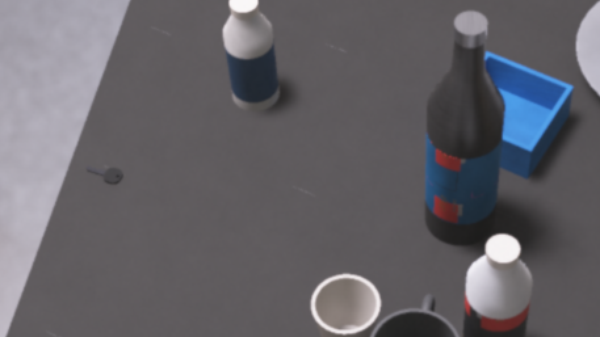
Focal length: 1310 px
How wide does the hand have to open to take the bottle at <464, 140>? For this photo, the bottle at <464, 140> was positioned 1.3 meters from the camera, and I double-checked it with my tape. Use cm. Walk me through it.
Distance from the camera ≈ 130.0 cm (from the question)
Endpoints: (427, 127), (502, 129)
Apparent span = √((502 − 427)² + (129 − 127)²) = 75 px
Actual span = distance from the camera × apparent span / focal length = 130.0 × 75 / 1310 = 7.4 cm
